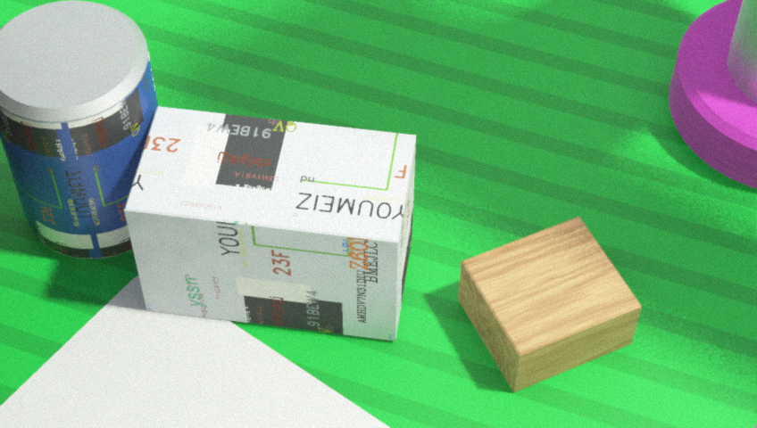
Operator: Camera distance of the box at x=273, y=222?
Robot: 61 cm
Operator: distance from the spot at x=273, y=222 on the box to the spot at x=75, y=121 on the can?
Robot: 9.6 cm
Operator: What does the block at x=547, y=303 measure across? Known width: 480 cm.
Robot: It looks closer to 7.1 cm, so I'd double-check that 480 cm.
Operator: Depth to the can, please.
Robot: 61.3 cm
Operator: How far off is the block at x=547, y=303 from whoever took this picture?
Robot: 64.3 cm
